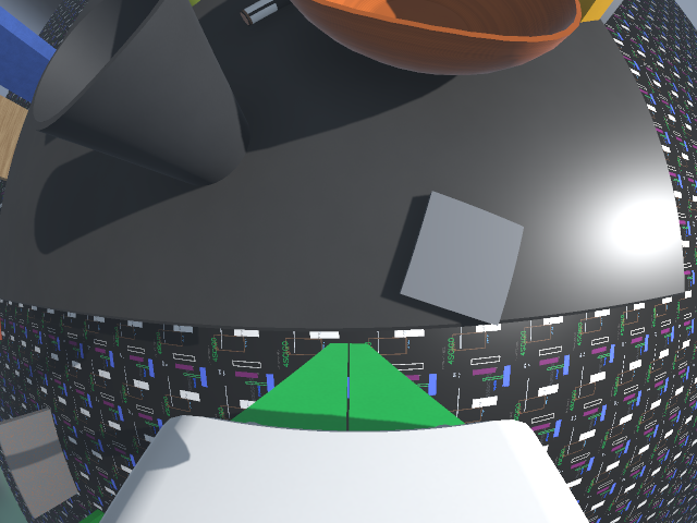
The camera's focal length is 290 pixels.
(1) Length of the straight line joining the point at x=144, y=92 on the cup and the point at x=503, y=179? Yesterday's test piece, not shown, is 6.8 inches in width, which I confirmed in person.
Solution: 6.4 inches.
